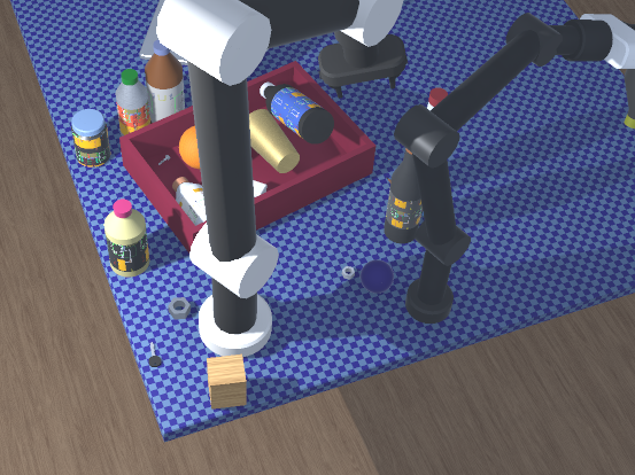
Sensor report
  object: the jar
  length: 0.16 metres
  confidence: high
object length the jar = 0.16 metres
